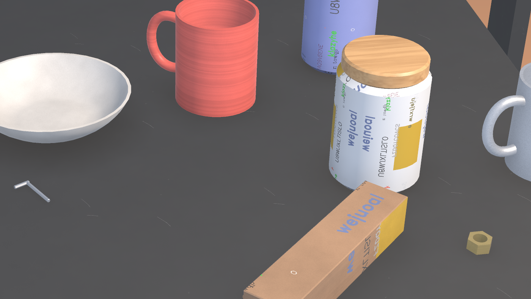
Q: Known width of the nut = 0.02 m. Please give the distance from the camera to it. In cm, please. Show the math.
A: Physical size = 2.0 cm (given)
Edges: (467, 241), (491, 244)
Size in pixels = √((491 - 467)² + (244 - 241)²) = 24 px
Focal length ≈ 1170 px
Depth = focal length · physical size / size in pixels = 1170 · 2.0 / 24 = 97.5 cm
